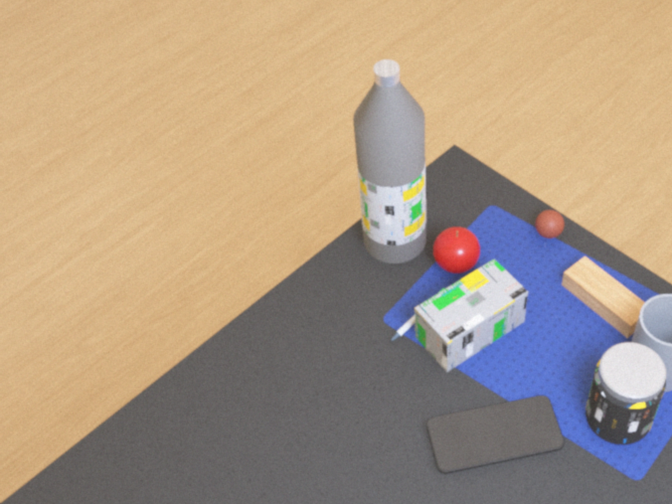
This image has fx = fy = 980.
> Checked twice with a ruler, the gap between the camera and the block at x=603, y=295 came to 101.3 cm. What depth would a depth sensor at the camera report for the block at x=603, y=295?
It's 101.3 cm, as stated.
